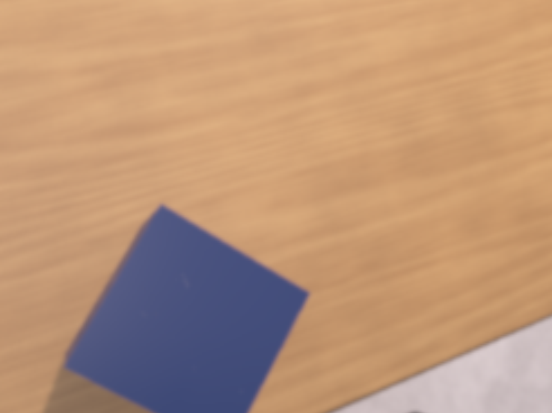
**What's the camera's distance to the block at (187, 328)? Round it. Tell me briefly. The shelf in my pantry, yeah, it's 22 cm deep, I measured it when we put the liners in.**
Estimated at 16 cm.

